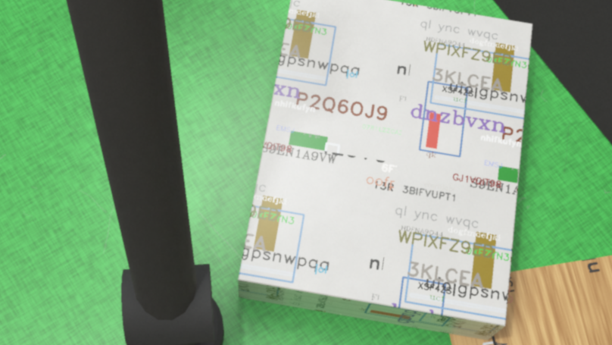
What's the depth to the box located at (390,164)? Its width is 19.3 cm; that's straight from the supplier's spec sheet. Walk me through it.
True span ~ 19.3 cm (as stated)
Endpoints: (264, 139), (517, 183)
Apparent span = sqrt((517 - 264)**2 + (183 - 139)**2) = 257 px
Focal length ~ 930 px
Depth = focal length * true span / apparent span = 930 * 19.3 / 257 = 69.8 cm
